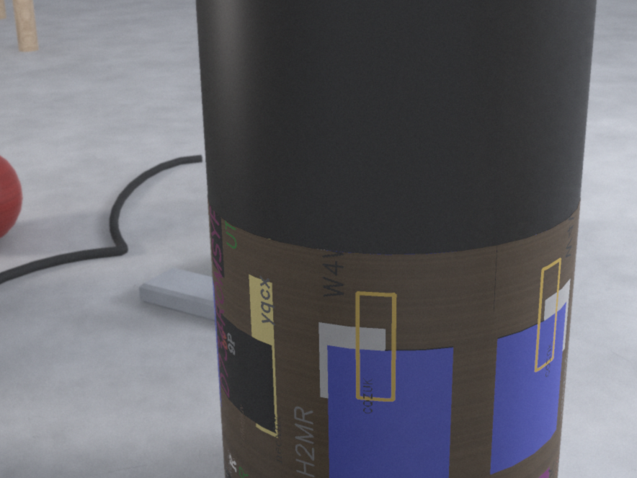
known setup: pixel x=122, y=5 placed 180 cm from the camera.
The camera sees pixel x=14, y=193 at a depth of 61 cm.
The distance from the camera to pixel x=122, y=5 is 180 cm.
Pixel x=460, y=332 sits 19.5 cm from the camera.
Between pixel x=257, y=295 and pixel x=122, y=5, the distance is 169.8 cm.
